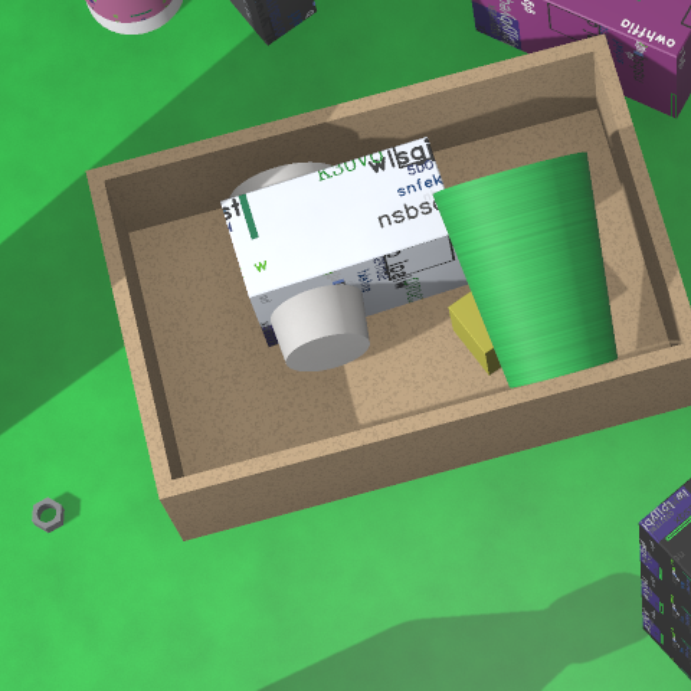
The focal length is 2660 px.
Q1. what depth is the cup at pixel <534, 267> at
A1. The depth of the cup at pixel <534, 267> is 4.6 ft.

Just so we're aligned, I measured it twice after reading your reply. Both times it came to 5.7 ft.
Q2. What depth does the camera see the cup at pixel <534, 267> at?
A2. The cup at pixel <534, 267> is at a depth of 5.7 ft.

